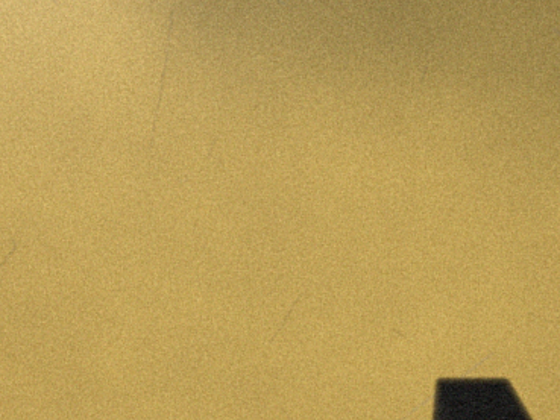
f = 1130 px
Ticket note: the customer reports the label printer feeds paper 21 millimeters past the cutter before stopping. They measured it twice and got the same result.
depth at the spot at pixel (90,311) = 317 millimeters
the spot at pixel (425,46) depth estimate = 291 millimeters
